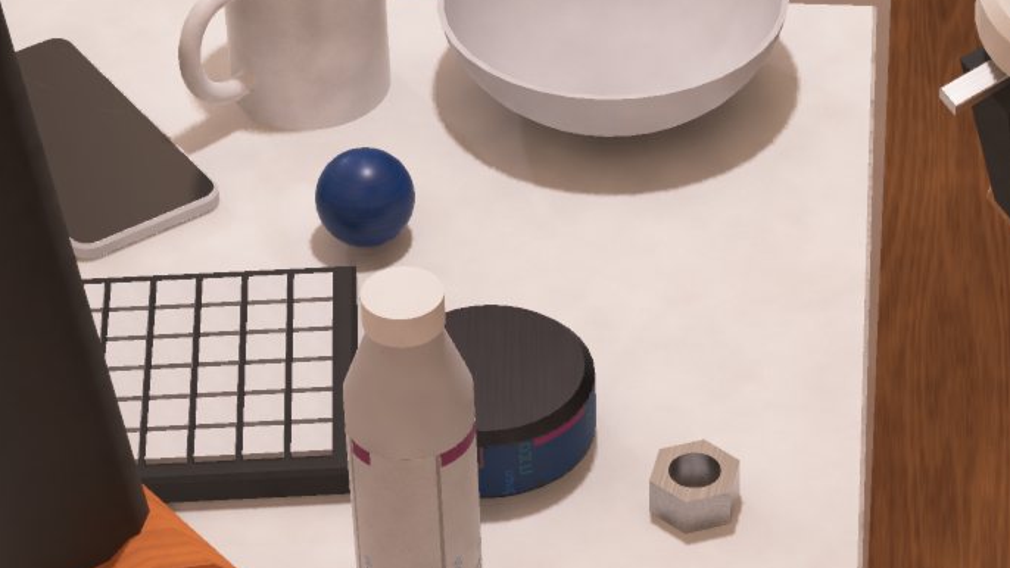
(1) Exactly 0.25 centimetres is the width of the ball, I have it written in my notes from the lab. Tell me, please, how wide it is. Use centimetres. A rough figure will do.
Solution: It looks closer to 4 centimetres, so I'd double-check that 0.25 centimetres.
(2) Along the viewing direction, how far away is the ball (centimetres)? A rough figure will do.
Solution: Approx. 148 centimetres
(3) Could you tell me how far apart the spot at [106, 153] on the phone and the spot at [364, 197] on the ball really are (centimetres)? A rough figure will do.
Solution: Approx. 14 centimetres
